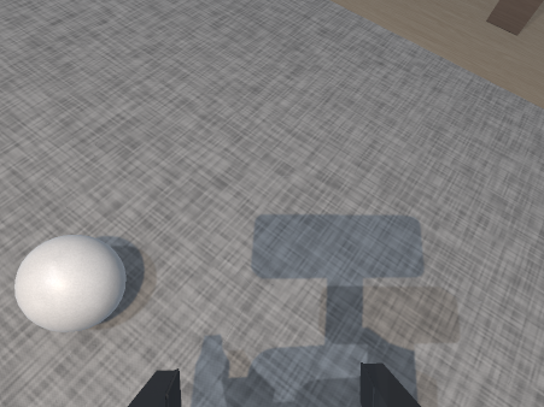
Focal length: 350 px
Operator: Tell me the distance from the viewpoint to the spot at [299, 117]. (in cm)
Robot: 28.6 centimetres.
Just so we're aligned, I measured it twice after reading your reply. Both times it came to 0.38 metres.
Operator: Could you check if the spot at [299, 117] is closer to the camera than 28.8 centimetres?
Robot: No.
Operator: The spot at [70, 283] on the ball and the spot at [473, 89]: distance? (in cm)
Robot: 47.3 centimetres.
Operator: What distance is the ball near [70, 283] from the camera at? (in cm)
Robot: 20.2 centimetres.
